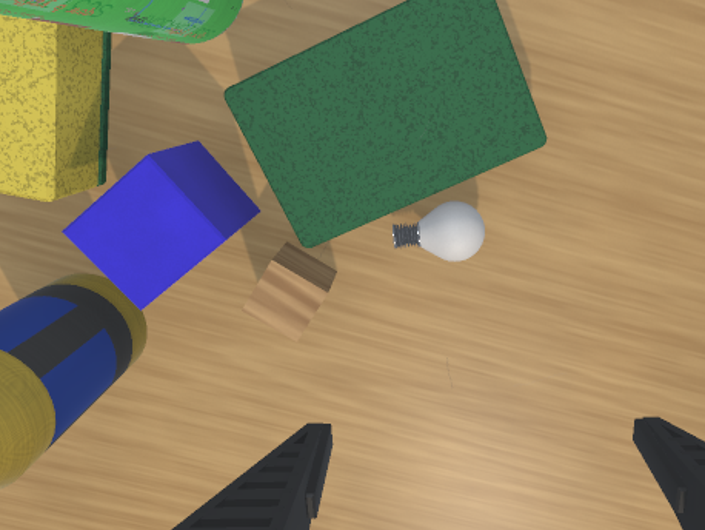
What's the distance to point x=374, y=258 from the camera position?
roughly 26.5 centimetres
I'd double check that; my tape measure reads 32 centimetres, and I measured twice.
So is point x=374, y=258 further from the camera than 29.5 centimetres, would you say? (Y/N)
Y
